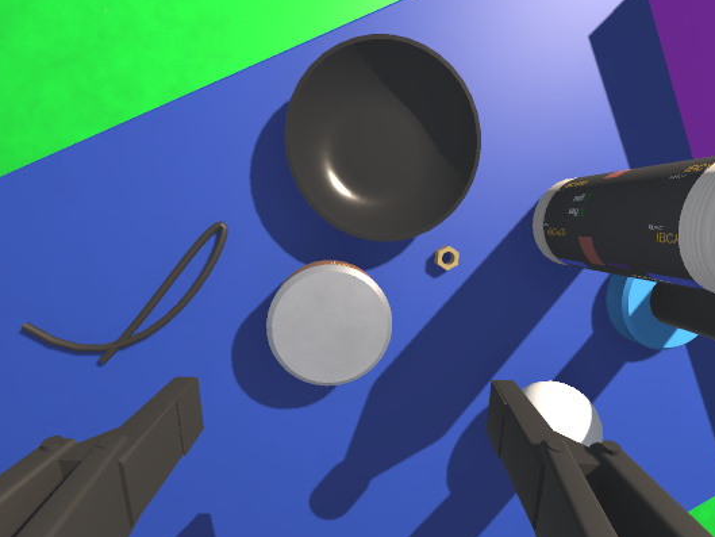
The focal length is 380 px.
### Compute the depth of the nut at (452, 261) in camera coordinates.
290 millimetres

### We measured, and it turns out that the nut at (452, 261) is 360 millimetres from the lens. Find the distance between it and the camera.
360 millimetres

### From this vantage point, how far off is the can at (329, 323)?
319 millimetres

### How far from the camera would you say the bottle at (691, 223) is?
207 millimetres

